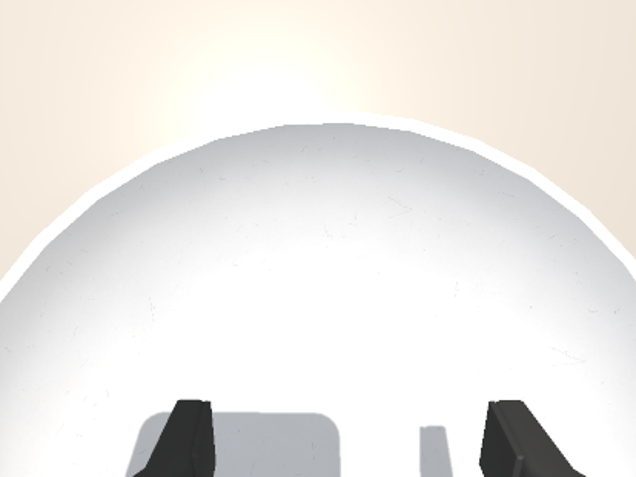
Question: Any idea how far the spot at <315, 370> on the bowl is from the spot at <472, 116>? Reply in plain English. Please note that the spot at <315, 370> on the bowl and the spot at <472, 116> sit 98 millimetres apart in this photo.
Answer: The stated value is 98 millimetres.

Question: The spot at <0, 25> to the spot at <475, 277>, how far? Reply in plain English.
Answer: Straight line: 169 millimetres.

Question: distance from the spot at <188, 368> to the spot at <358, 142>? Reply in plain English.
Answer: I get 84 millimetres.

